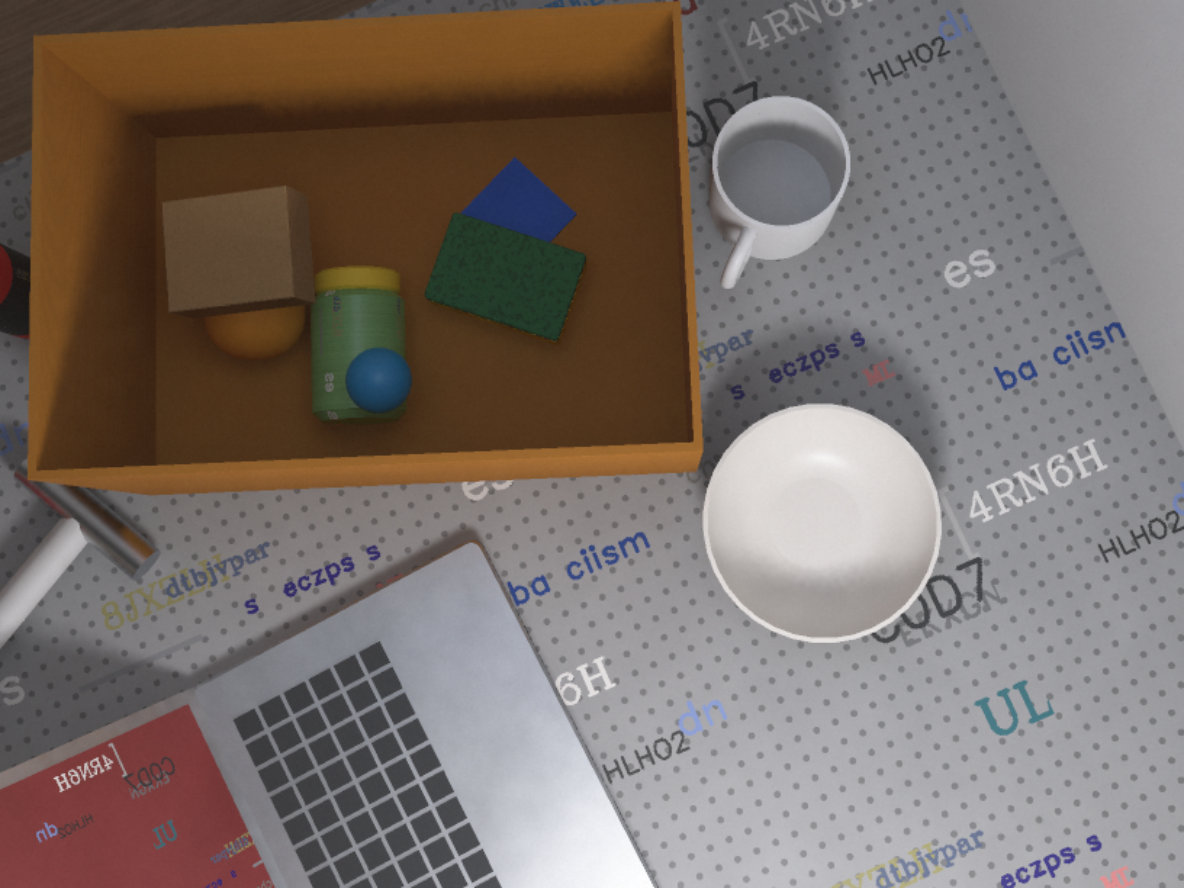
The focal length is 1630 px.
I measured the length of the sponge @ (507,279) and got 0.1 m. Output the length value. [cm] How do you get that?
Physical size ≈ 10.0 cm (as stated)
So the length is 10.0 cm.
